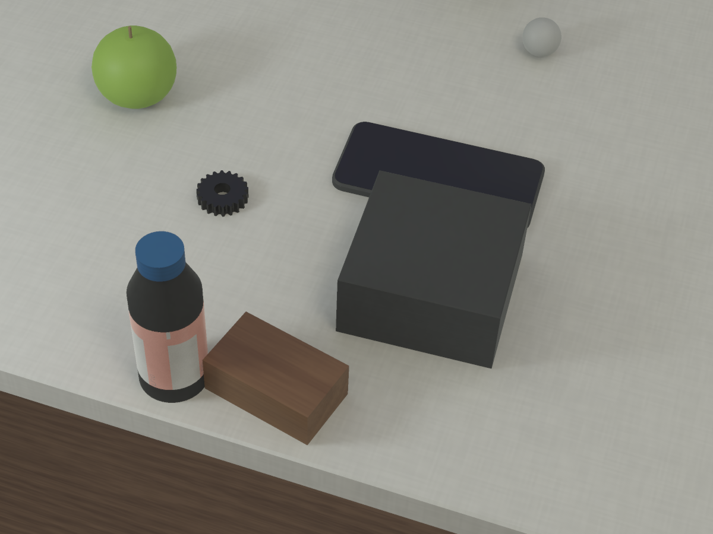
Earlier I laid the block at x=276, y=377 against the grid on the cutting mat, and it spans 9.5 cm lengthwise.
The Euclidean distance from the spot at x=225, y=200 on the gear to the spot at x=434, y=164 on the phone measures 17.4 cm.
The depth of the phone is 113.2 cm.
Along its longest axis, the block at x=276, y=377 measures 9.5 cm.
